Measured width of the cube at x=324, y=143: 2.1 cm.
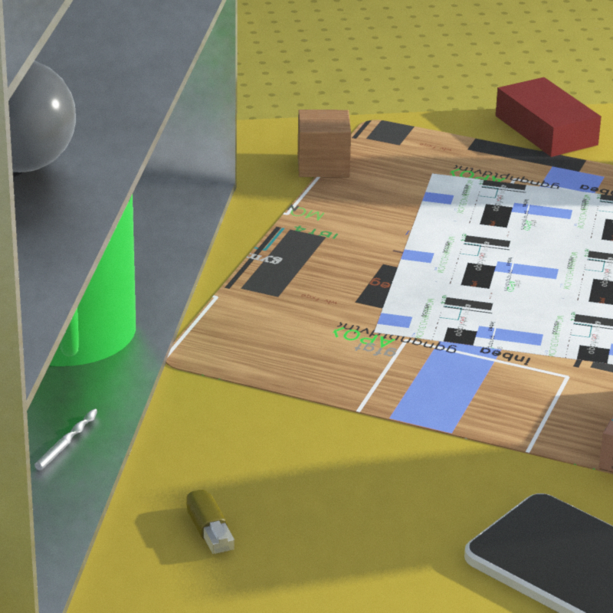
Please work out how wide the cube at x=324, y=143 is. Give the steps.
Actual span: about 2.1 cm, as given
So the width is 2.1 cm.
